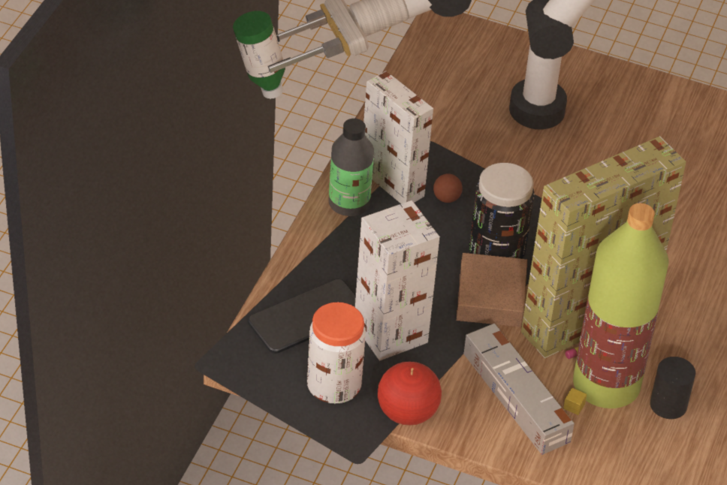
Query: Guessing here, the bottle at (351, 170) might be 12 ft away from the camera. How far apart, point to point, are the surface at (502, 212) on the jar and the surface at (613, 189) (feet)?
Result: 0.7 ft
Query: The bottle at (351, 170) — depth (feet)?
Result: 9.7 ft
